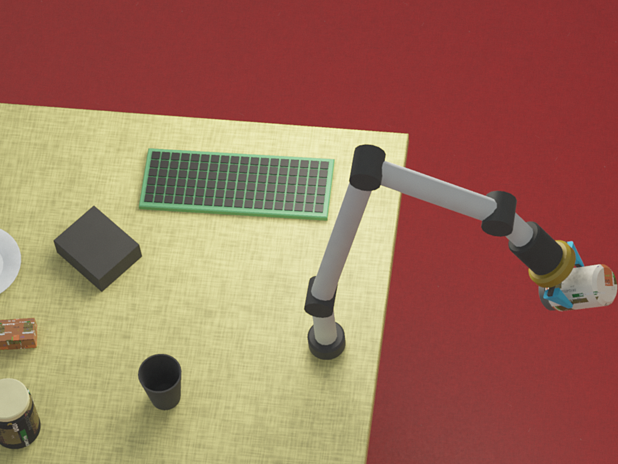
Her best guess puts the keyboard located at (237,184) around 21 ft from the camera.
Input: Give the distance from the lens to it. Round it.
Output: Roughly 16 ft.
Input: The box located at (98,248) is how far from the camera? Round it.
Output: Its depth is about 16 ft.
